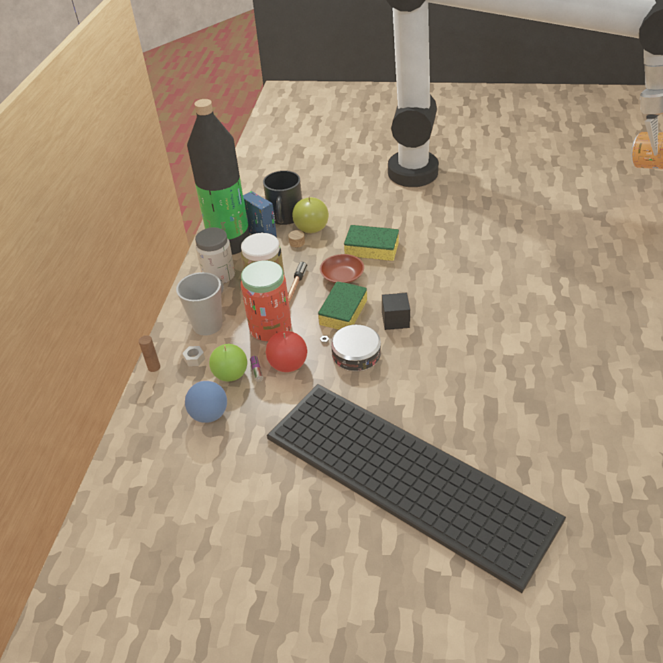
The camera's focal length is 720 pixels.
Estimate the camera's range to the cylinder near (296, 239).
57.8 inches.
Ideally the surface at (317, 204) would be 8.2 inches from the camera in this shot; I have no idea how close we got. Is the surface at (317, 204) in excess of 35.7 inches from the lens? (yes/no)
yes
